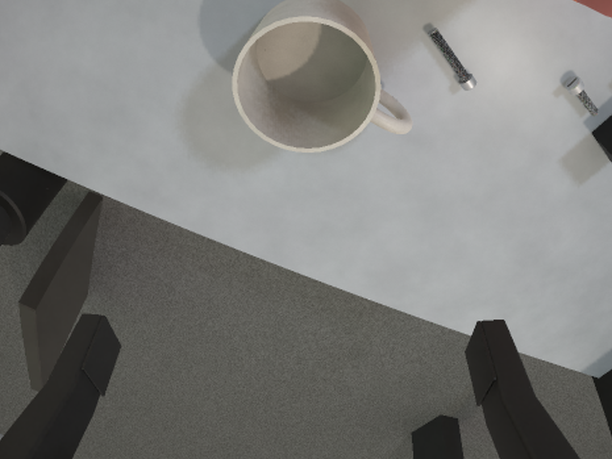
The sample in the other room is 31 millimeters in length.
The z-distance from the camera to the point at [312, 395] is 1915 millimeters.
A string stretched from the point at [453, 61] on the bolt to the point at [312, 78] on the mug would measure 106 millimeters.
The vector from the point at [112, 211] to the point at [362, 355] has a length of 1079 millimeters.
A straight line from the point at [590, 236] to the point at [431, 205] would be 192 millimeters long.
